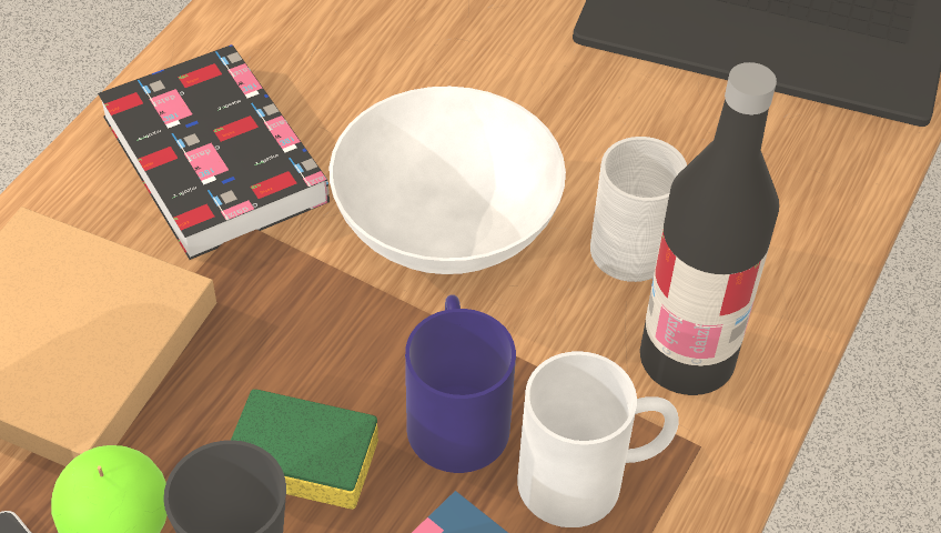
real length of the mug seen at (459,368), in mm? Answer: 127
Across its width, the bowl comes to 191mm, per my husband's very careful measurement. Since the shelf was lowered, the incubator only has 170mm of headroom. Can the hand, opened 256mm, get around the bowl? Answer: Yes
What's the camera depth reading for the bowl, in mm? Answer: 1280
